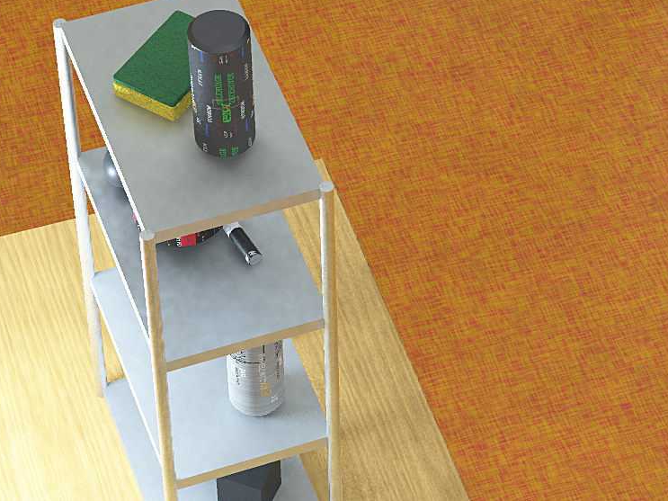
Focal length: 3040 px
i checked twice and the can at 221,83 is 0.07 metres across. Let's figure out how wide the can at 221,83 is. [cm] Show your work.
Actual size ≈ 7.0 cm (your figure)
Answer: 7.0 cm
